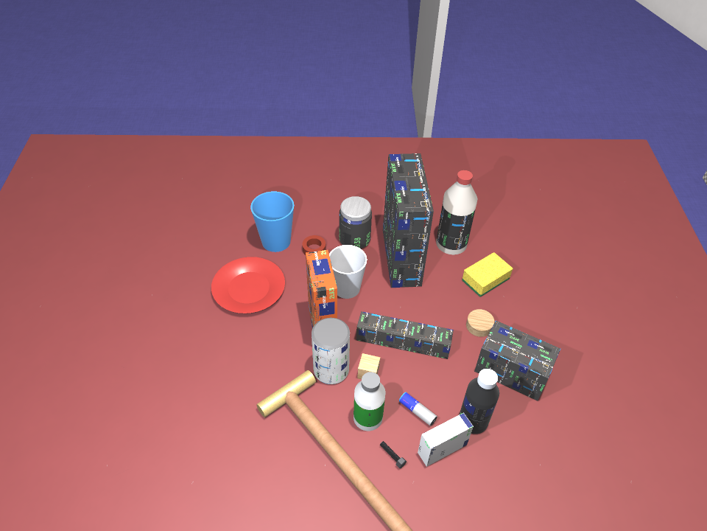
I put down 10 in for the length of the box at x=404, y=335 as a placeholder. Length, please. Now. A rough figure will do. 7 in
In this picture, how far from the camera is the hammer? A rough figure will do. 40 in
